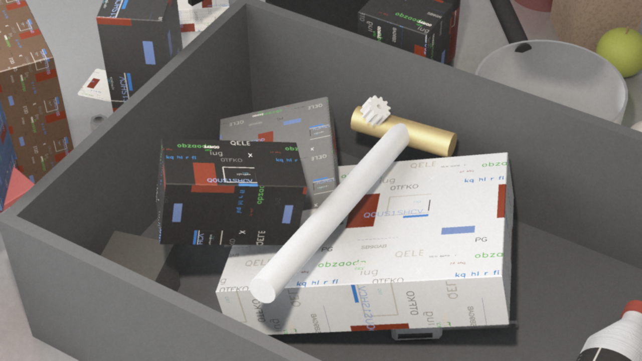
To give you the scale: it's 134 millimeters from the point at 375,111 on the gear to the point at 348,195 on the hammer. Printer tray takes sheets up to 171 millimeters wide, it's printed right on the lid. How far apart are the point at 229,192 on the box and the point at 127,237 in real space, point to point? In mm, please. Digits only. 182
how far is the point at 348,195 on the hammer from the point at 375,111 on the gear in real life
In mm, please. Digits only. 134
